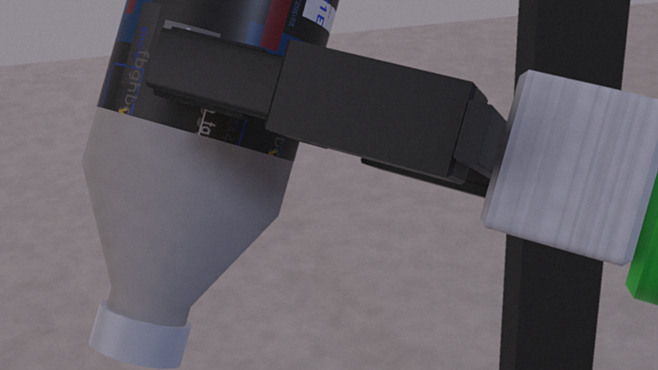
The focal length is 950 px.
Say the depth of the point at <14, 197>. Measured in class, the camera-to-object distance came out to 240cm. 240cm
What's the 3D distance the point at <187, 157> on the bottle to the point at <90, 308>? 175.2cm
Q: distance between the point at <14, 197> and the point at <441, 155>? 235.7cm
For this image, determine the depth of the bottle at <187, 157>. 23.3cm
